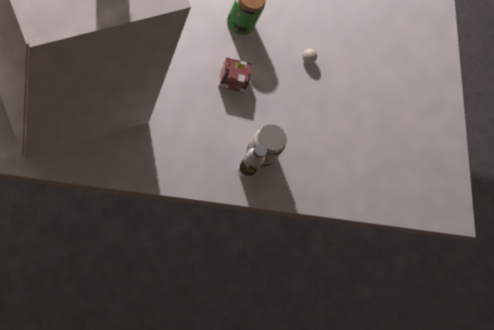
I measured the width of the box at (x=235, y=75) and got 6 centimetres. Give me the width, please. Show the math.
True size = 6.0 cm (your figure)
There's nothing to calculate: the width is 6.0 cm.
